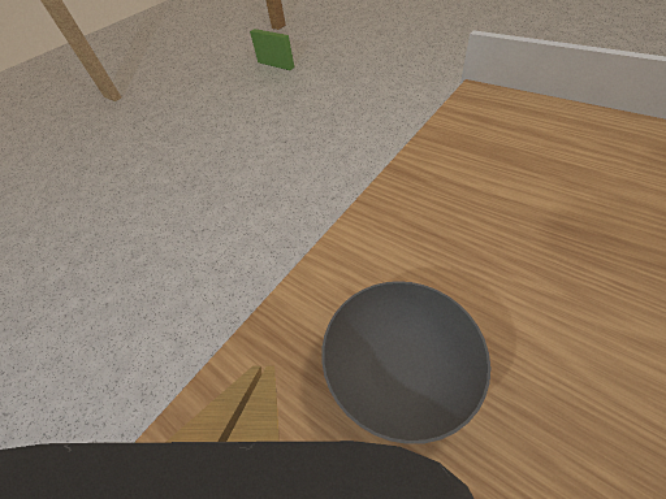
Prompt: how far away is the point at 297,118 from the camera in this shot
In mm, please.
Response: 2127

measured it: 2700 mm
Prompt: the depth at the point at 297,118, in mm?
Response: 2700

